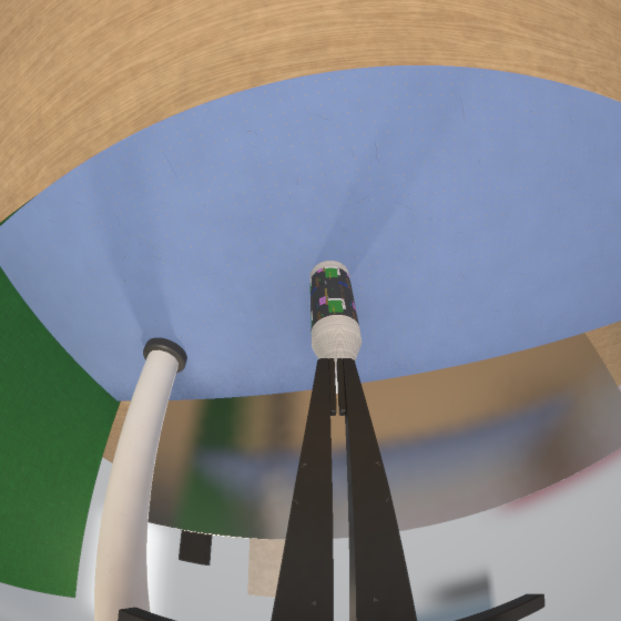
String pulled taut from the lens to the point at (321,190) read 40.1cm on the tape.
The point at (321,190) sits 40.1cm from the camera.
